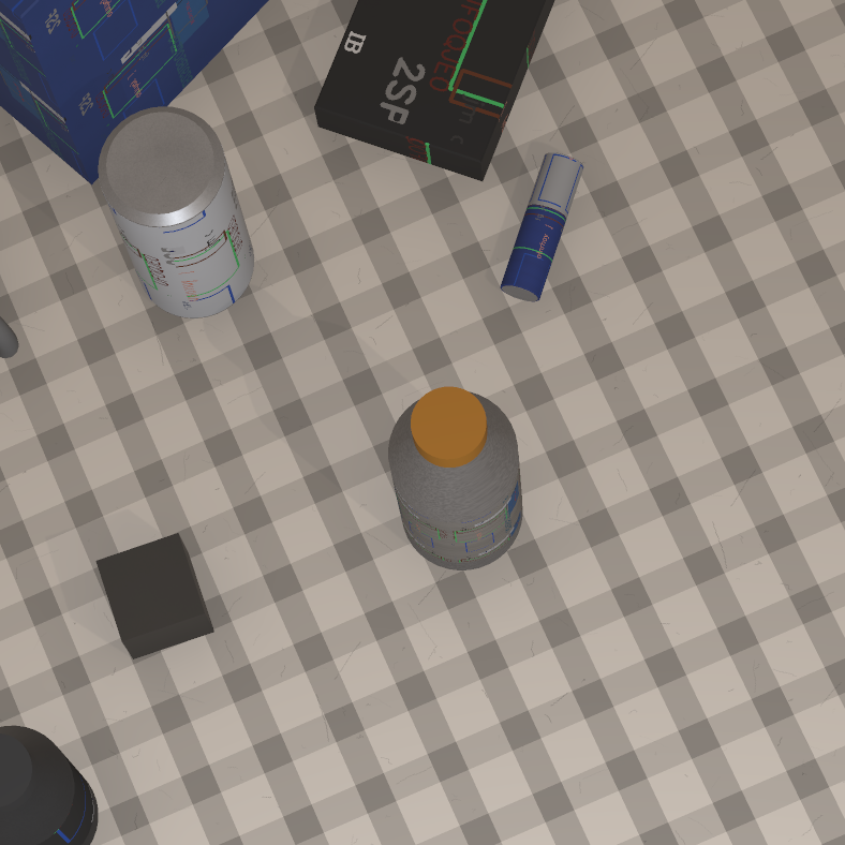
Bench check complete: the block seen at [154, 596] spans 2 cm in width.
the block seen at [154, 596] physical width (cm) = 2
